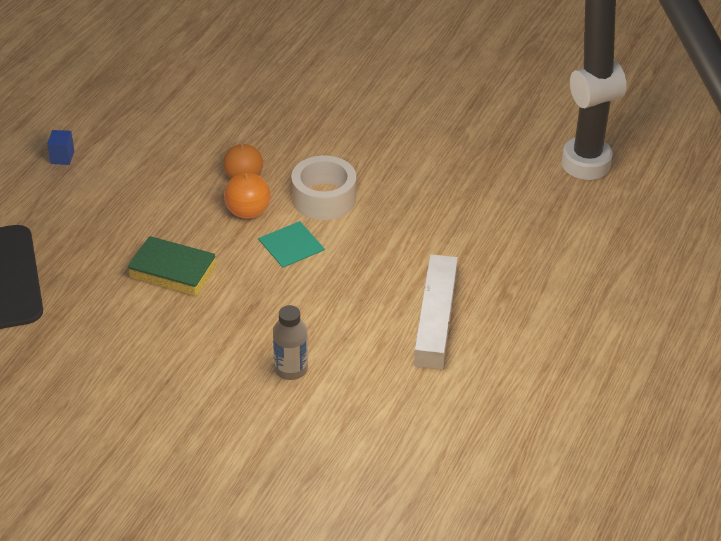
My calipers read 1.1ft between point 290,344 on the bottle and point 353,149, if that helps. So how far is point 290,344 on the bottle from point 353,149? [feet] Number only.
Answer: 1.1
